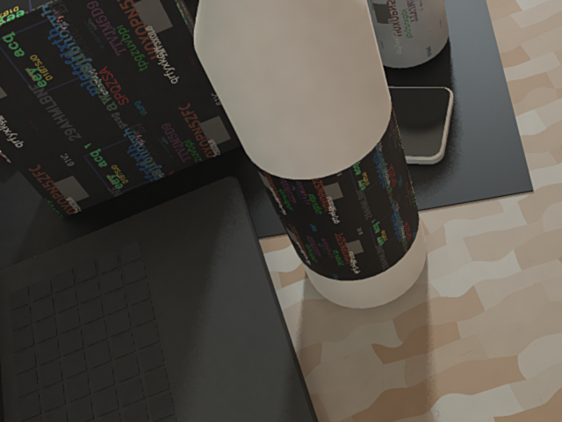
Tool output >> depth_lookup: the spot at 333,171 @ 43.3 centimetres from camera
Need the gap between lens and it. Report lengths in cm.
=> The camera is 43.3 centimetres from the spot at 333,171.
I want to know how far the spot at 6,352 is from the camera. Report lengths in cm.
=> It's 60.7 centimetres away.
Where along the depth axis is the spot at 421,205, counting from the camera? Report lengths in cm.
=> The camera is 59.3 centimetres from the spot at 421,205.
